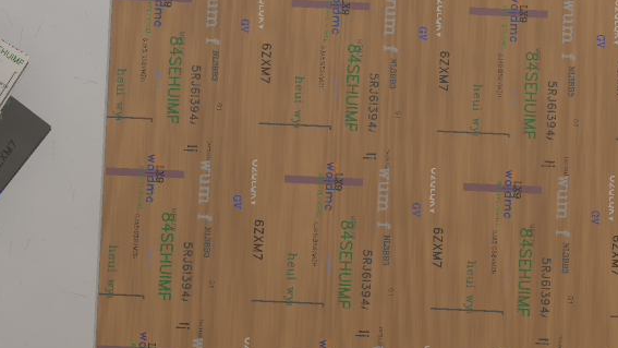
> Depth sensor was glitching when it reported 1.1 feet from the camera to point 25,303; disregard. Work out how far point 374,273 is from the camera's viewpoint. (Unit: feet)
16.2
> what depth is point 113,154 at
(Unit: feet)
16.2
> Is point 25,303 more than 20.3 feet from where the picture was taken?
no
